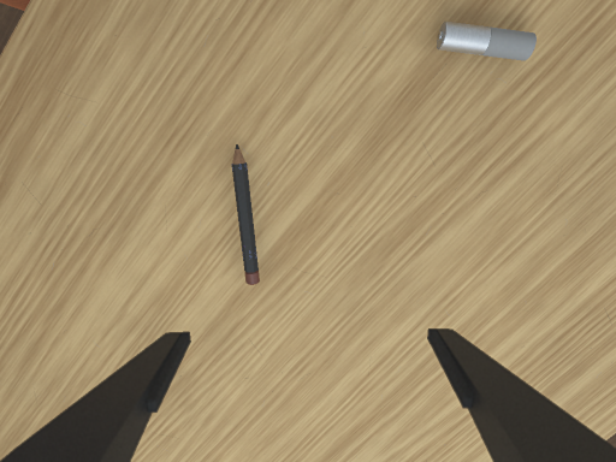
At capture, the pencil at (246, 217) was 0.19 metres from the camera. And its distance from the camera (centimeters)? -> 19
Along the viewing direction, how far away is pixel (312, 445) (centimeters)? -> 24.1
